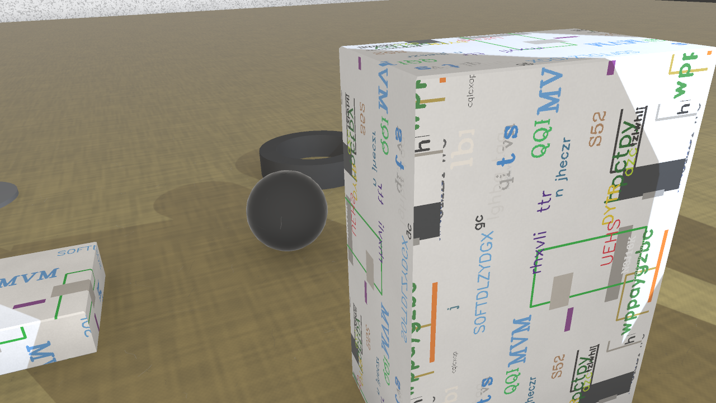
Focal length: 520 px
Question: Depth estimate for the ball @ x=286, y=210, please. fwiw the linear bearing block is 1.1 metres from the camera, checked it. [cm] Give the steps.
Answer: Actual size ≈ 5.4 cm
Edges: (250, 192), (323, 228)
Apparent size = sqrt((323 - 250)^2 + (228 - 192)^2) = 81 px
Depth = focal length * actual size / apparent size = 520 * 5.4 / 81 = 34.7 cm
